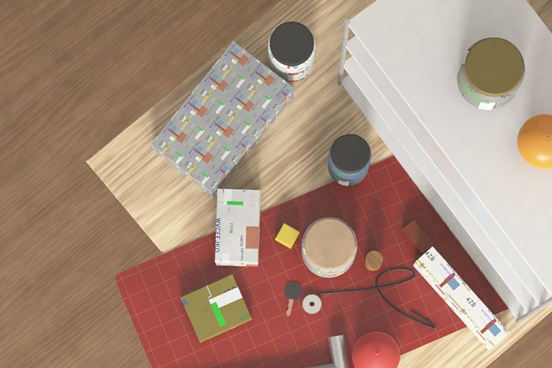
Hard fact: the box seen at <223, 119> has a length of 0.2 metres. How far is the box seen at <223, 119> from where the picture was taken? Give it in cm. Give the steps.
Real span ≈ 20.0 cm (as stated)
Opposite edges: (180, 172), (265, 66)
Span in the image = √((265 - 180)² + (172 - 66)²) = 136 px
Focal length ≈ 2210 px
Depth = focal length · real span / span in the image = 2210 · 20.0 / 136 = 325.0 cm
